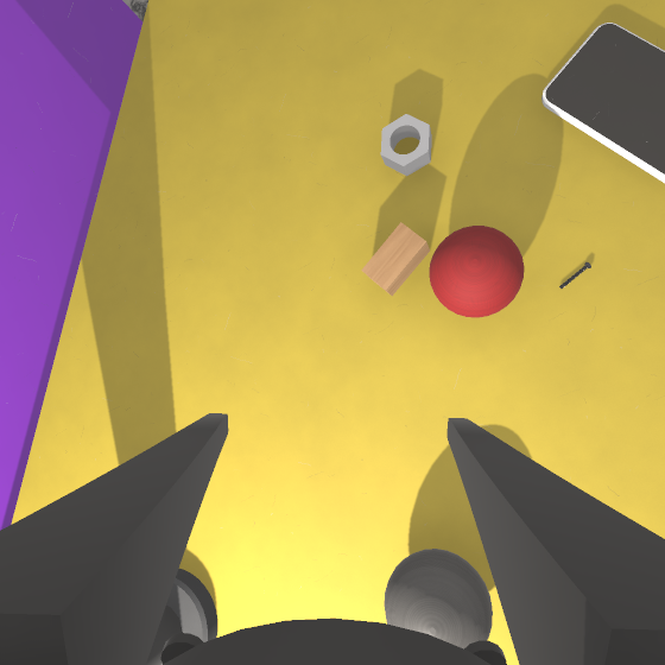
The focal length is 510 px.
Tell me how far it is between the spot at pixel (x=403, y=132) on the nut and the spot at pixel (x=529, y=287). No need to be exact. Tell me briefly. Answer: ~0.16 meters
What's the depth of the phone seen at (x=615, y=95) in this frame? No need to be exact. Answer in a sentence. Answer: The phone seen at (x=615, y=95) sits about 0.38 meters away.
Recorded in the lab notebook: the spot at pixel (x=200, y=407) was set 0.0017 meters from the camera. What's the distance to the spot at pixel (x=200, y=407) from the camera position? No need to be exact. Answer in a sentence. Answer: Roughly 0.46 meters. The 0.0017 meters figure must have the wrong number or unit.
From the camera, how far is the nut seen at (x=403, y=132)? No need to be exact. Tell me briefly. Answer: About 0.42 meters from the camera.
